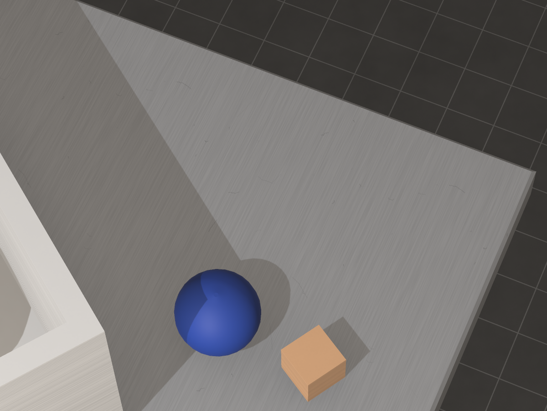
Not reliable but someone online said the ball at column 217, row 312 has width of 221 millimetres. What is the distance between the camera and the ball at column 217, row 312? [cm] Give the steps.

True size: about 4.2 cm
Endpoints: (175, 318), (260, 306)
Apparent size = sqrt((260 - 175)^2 + (318 - 306)^2) = 86 px
Focal length: about 1890 px
Depth = focal length * true size / apparent size = 1890 * 4.2 / 86 = 92.3 cm
